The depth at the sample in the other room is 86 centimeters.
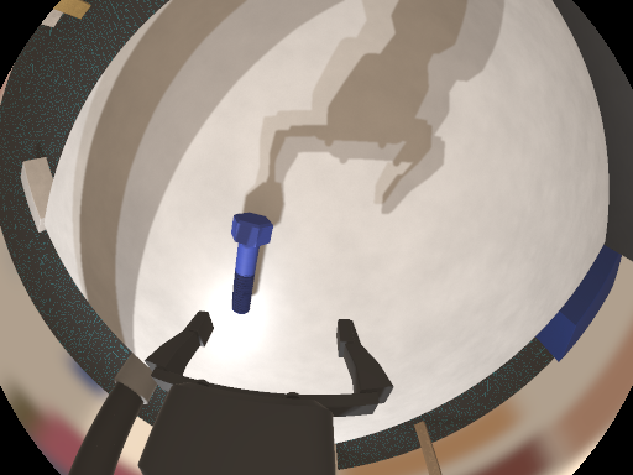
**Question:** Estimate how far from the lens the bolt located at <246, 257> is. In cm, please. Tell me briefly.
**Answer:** Maybe 14.3 centimeters.

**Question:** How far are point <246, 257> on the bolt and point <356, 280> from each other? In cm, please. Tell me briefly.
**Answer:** Approximately 8.9 centimeters.

